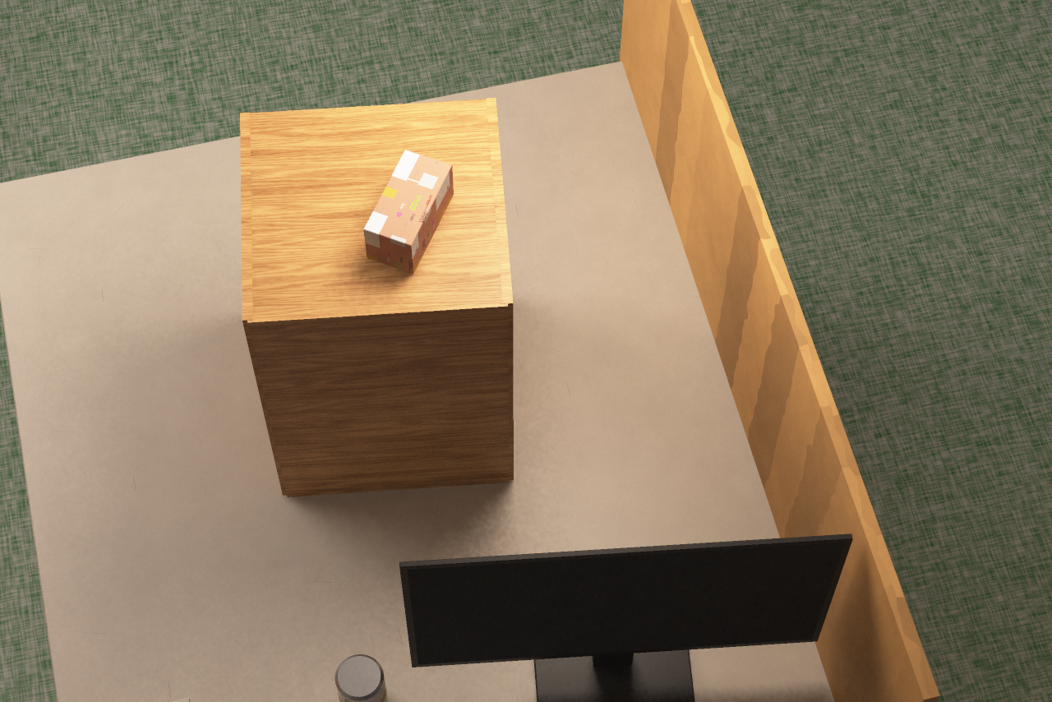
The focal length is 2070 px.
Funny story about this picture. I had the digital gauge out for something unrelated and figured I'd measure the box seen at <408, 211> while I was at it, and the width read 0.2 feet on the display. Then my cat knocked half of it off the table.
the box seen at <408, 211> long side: 0.4 feet
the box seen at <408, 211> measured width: 0.2 feet
